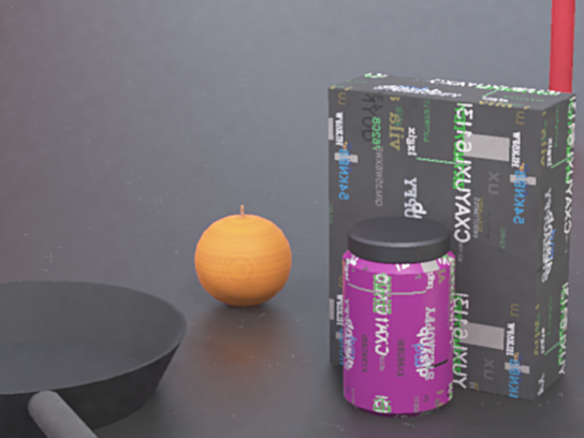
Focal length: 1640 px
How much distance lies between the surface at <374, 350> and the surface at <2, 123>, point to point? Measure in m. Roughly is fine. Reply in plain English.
Straight-line distance, the surface at <374, 350> to the surface at <2, 123>: 1.05 m.
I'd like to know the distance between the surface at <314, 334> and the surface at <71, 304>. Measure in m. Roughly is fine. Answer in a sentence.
The Euclidean distance from the surface at <314, 334> to the surface at <71, 304> measures 0.19 m.
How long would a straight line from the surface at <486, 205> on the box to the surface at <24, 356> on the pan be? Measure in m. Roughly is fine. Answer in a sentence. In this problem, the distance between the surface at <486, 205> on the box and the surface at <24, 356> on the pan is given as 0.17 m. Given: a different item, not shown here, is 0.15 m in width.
Taking depth into account, the surface at <486, 205> on the box and the surface at <24, 356> on the pan are 0.17 m apart.
